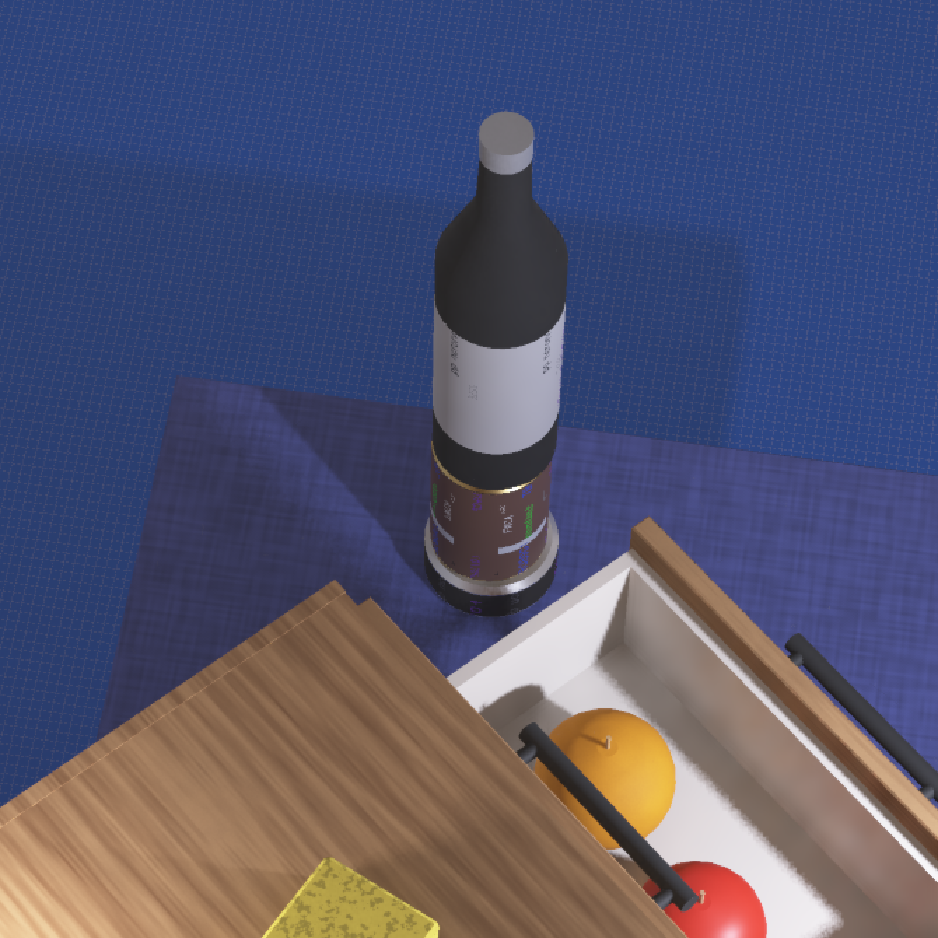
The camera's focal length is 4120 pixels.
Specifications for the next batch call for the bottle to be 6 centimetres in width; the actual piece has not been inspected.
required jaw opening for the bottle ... 7 centimetres
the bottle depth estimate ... 234 centimetres
